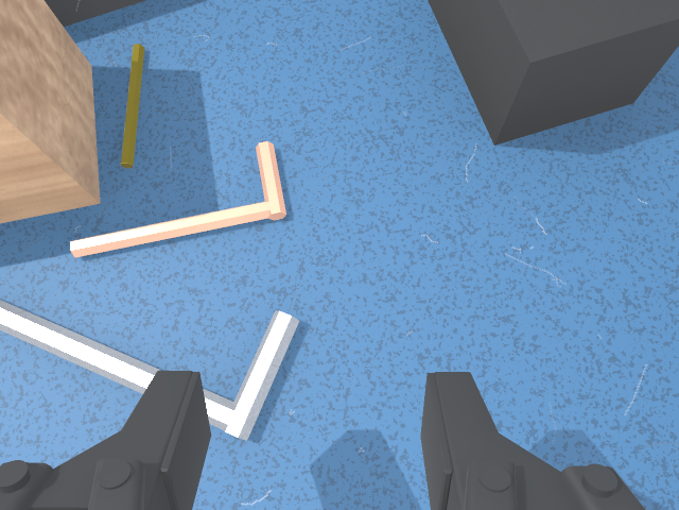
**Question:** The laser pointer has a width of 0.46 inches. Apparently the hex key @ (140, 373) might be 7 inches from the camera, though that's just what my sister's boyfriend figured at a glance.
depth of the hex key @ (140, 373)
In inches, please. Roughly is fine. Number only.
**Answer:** 6

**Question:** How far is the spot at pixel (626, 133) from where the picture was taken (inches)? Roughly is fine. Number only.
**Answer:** 7

